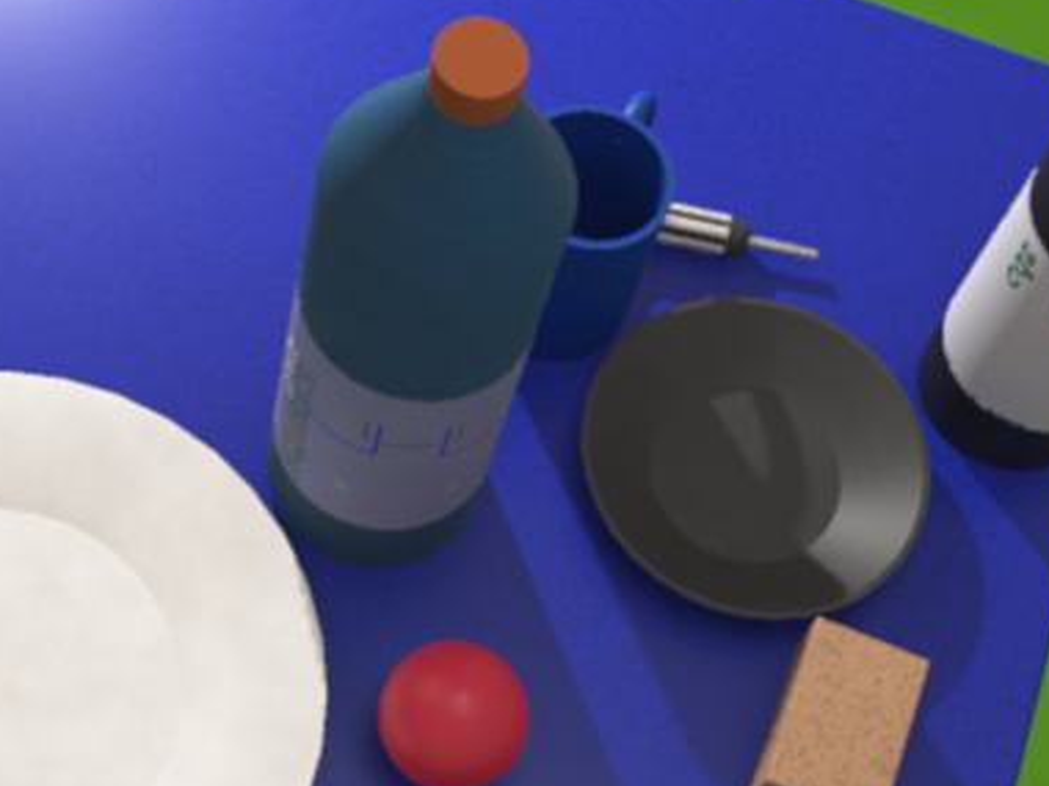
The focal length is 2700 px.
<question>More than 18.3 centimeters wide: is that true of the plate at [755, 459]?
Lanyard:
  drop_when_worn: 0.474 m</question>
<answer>no</answer>
